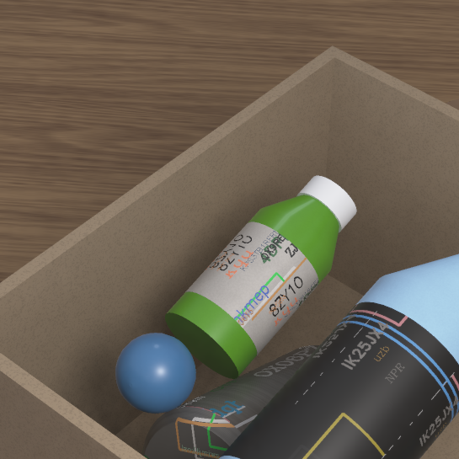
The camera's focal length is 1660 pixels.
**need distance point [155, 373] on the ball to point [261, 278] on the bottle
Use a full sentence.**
The 3D distance between point [155, 373] on the ball and point [261, 278] on the bottle comes to 81mm.

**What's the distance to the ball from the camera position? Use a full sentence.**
The distance from the camera to the ball is 798mm.

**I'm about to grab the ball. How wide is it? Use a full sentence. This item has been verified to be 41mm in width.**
The span of the ball from edge to edge is 41mm.

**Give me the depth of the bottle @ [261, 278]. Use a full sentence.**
The z-distance from the camera to the bottle @ [261, 278] is 880mm.

